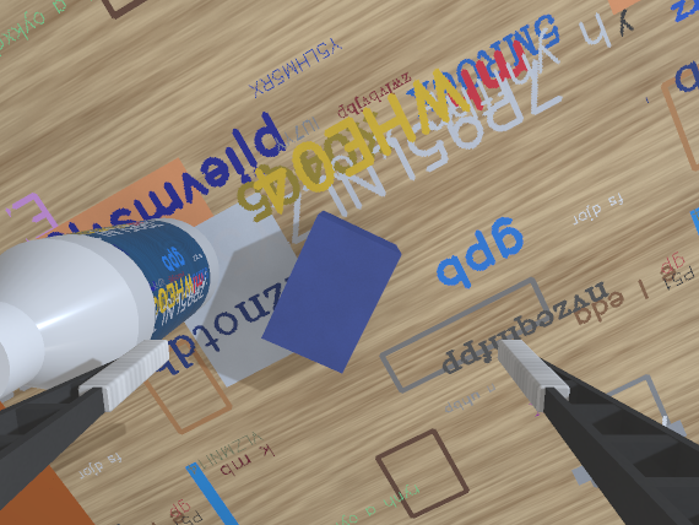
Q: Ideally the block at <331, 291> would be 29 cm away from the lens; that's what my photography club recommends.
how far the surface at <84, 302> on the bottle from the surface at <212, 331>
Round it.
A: 11 cm
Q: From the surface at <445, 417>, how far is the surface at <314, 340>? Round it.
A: 11 cm
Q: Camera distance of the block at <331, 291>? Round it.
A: 21 cm
